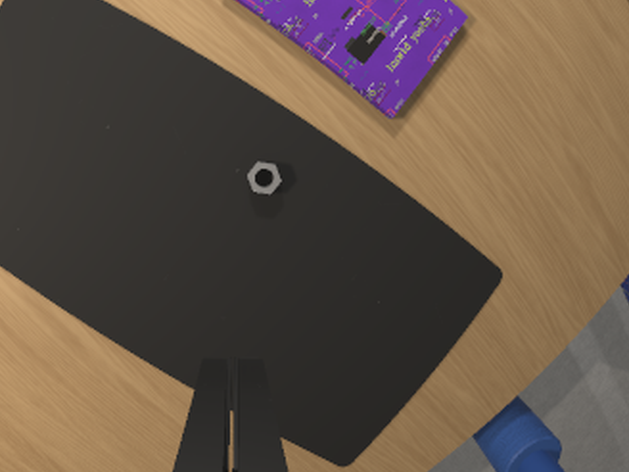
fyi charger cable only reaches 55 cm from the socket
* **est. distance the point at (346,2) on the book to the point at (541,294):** 36 cm
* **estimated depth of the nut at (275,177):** 39 cm
